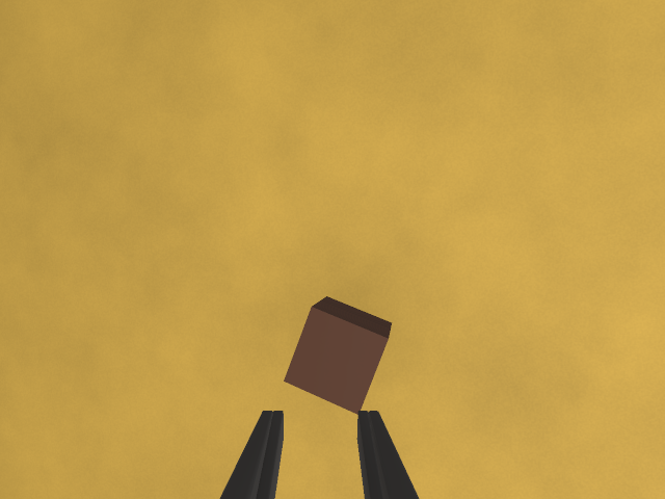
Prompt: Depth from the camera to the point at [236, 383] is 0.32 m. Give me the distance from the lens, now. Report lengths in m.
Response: 0.32 m

